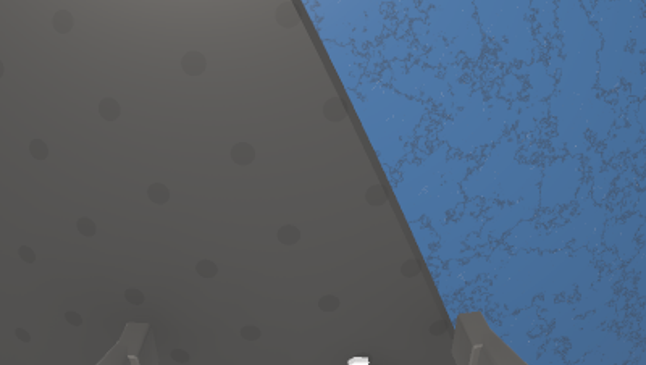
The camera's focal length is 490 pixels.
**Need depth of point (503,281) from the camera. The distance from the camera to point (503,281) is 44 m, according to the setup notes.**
44 m can't be right. It looks like about 44.5 inches.

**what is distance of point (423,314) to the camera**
5.3 inches

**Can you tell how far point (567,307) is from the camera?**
46.6 inches

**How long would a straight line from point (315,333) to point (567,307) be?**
50 inches

